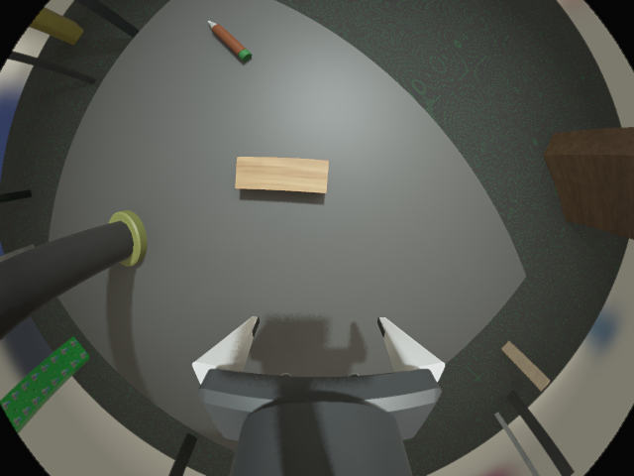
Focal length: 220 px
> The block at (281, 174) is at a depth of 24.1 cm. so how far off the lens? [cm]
It's 24.1 centimeters, as stated.
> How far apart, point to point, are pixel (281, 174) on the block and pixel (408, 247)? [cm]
I get 19.4 centimeters.
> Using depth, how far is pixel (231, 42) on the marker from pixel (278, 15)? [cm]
Straight line: 8.8 centimeters.
